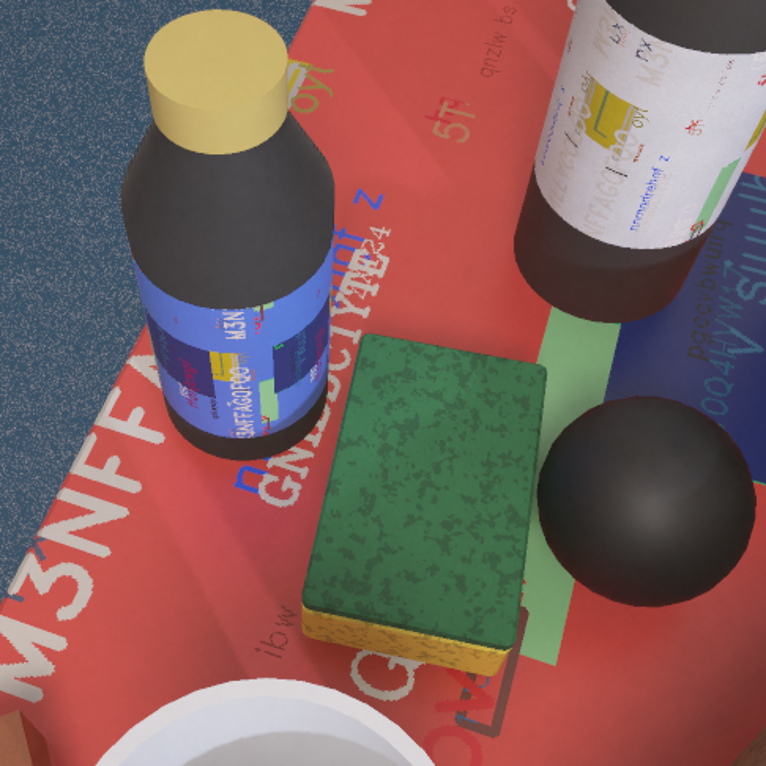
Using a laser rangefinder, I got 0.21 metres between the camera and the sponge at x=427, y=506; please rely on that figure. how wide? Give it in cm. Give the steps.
Distance = 21.0 cm (from the question)
Opposite edges: (327, 480), (528, 523)
Apparent size = sqrt((528 - 327)^2 + (523 - 480)^2) = 206 px
Focal length: about 1050 px
True size = distance * apparent size / focal length = 21.0 * 206 / 1050 = 4.1 cm
